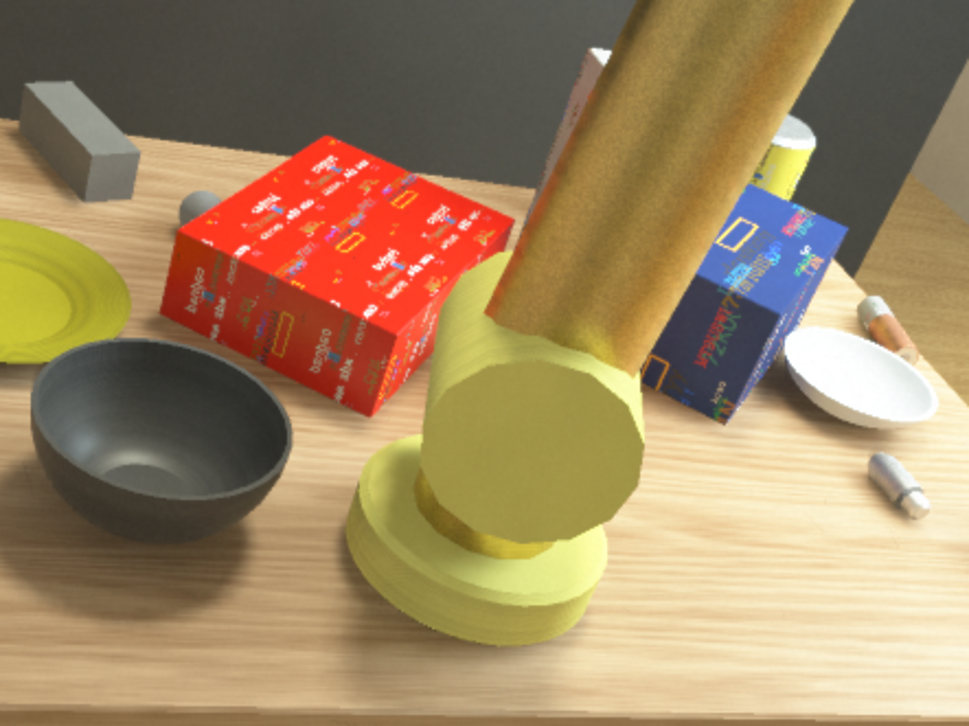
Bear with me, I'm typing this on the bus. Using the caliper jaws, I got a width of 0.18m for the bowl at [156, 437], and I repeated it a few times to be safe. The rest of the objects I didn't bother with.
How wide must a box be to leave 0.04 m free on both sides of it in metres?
0.26 m.

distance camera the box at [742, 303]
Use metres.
About 1.26 m.

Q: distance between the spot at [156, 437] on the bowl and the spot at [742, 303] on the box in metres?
About 0.534 m.

